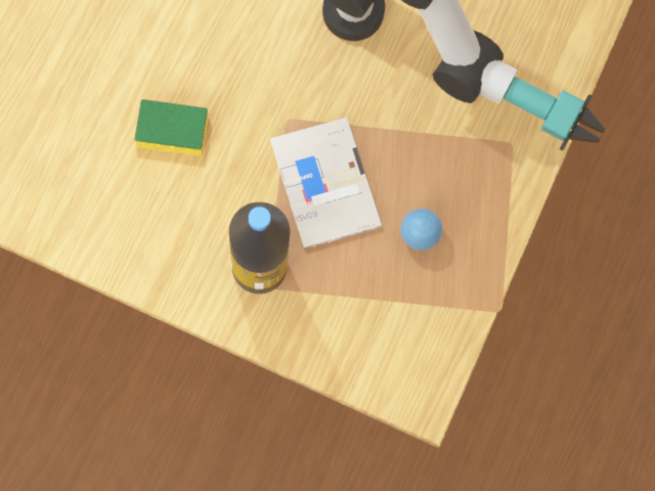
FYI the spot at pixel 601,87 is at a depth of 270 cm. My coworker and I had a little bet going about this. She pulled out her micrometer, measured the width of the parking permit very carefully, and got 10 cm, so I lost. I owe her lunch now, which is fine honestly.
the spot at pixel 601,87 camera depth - 270 cm
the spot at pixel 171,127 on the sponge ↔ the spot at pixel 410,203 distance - 36 cm
